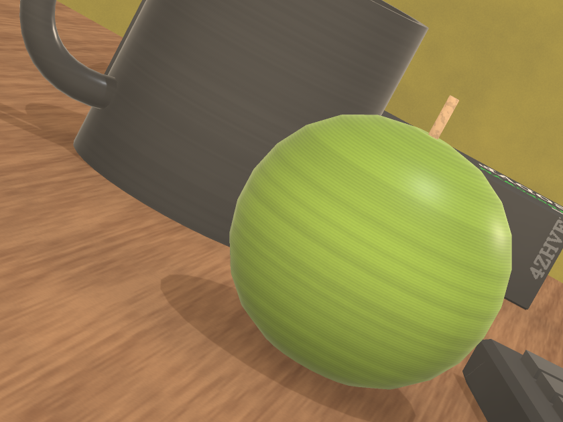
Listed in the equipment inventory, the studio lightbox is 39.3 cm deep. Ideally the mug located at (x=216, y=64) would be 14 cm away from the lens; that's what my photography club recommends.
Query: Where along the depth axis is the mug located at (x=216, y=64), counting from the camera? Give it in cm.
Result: ~45.3 cm
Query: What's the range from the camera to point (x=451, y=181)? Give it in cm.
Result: ~36.2 cm
